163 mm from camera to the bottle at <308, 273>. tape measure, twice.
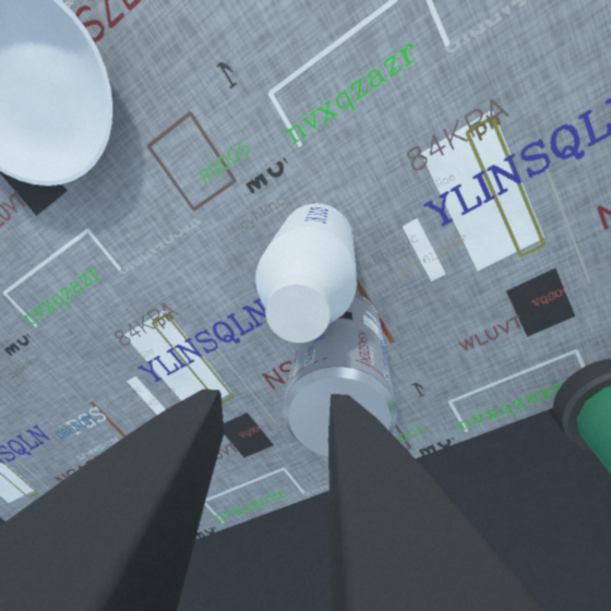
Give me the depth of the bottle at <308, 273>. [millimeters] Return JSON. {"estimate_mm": 163}
